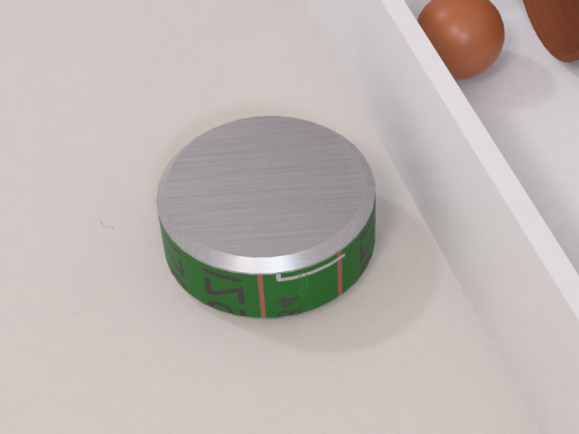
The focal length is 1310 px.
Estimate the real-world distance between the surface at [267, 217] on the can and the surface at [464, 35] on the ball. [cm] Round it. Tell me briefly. Straight line: 13 cm.
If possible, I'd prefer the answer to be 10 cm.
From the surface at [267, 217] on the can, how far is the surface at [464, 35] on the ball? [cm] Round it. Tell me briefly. About 13 cm apart.
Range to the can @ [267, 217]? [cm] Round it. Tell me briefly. Somewhere near 49 cm.
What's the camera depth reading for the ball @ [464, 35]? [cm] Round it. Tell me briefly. Roughly 56 cm.
